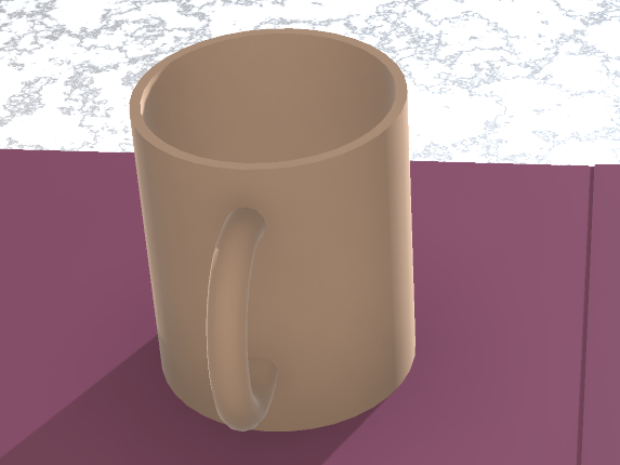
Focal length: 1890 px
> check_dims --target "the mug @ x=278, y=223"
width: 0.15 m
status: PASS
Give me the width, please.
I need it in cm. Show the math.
True span ≈ 15.0 cm (given)
No estimate is needed, so the answer is 15.0 cm.
